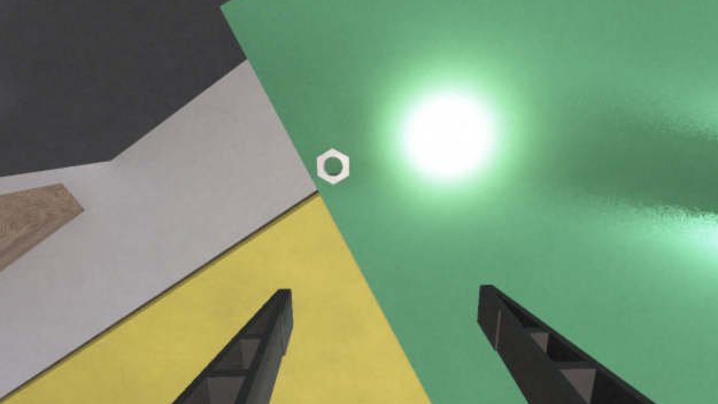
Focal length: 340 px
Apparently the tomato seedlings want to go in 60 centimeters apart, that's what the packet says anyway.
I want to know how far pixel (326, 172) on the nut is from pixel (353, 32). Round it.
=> Straight line: 8 centimeters.
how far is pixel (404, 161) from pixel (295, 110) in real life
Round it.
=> Somewhere around 8 centimeters.
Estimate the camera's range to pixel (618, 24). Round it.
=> I'd estimate 20 centimeters.
